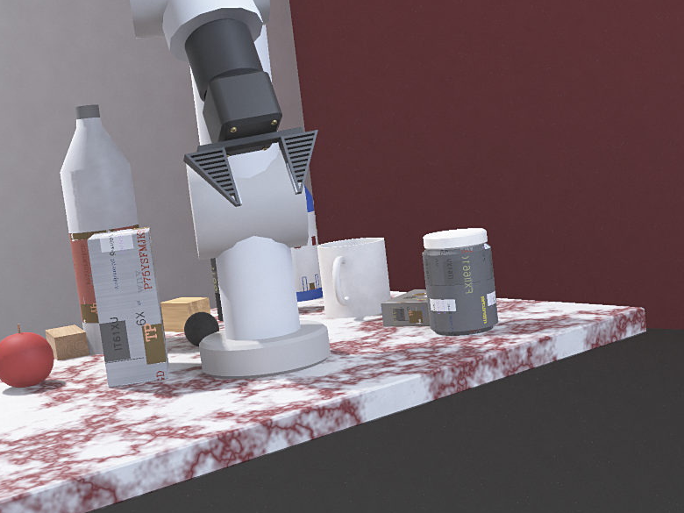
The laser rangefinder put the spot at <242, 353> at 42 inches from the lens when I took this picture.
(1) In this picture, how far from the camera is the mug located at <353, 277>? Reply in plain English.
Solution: The camera sees the mug located at <353, 277> at a depth of 53.7 inches.
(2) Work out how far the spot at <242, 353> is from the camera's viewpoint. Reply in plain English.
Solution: Measured from the camera, the spot at <242, 353> is 42 inches away.
